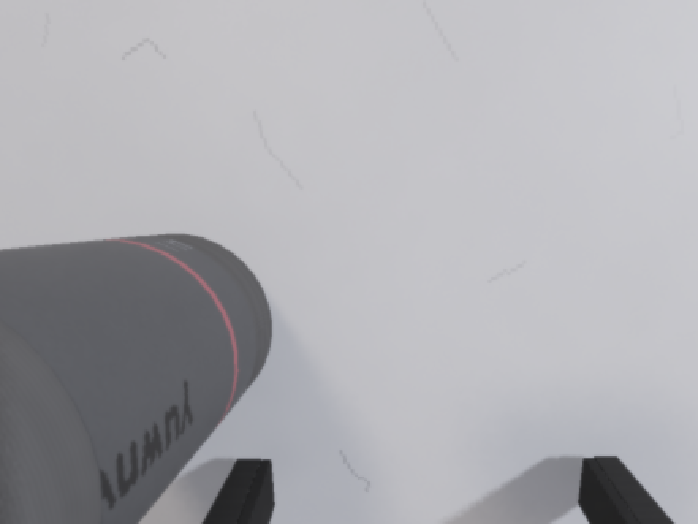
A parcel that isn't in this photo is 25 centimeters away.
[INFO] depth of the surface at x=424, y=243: 11.7 centimeters.
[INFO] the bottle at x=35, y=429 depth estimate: 4.4 centimeters.
